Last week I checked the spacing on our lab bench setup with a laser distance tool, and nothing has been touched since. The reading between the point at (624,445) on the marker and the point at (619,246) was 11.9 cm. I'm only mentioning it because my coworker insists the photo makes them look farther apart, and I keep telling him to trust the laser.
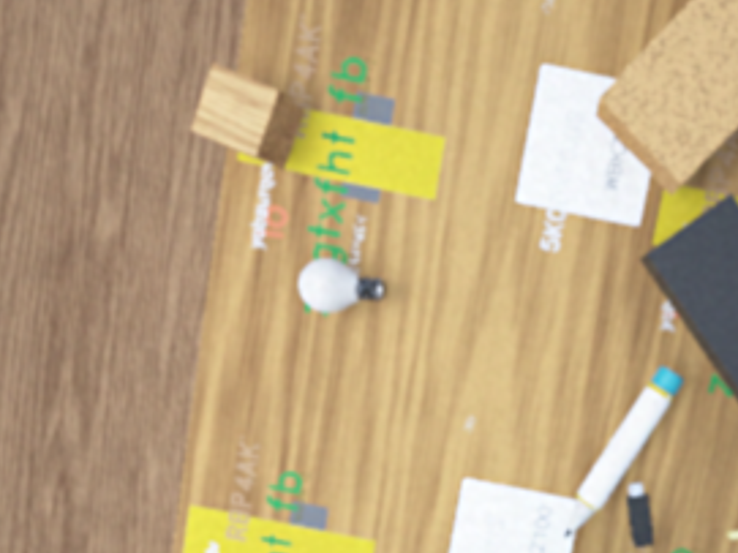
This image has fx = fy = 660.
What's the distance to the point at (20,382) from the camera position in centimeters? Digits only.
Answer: 155.5
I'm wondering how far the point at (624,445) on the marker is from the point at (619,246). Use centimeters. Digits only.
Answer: 11.9
